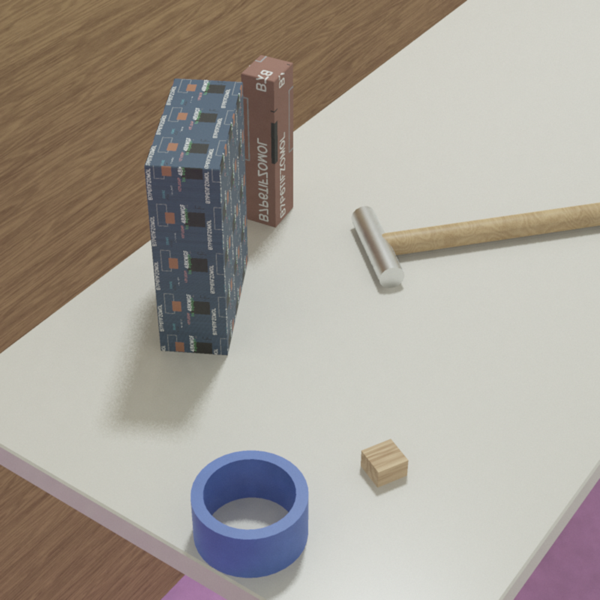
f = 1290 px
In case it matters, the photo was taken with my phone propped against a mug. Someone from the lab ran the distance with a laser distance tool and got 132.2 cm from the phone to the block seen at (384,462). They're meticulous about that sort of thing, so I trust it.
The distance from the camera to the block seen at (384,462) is 132.2 cm.
